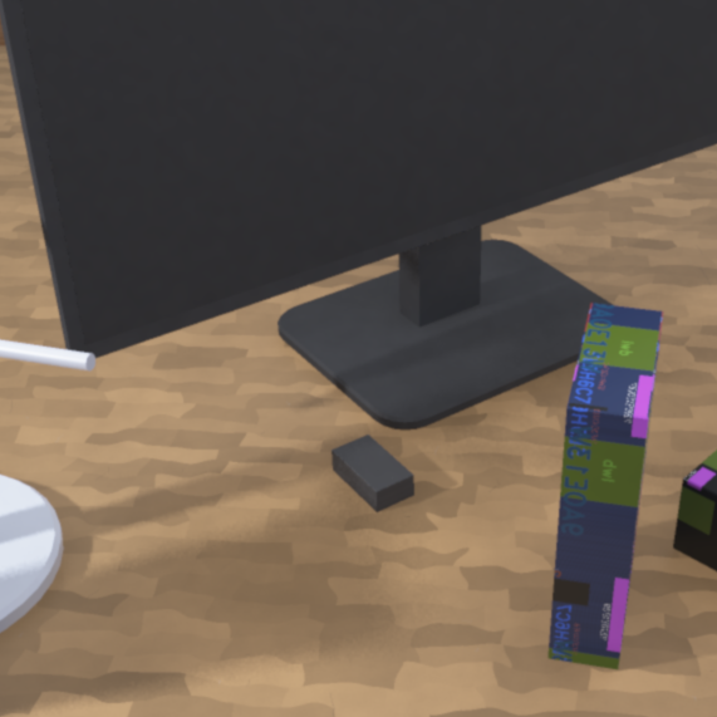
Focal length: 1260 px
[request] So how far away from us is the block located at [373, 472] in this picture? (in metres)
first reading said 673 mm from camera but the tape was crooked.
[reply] 0.764 m
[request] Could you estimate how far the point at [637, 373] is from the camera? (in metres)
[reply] 0.584 m
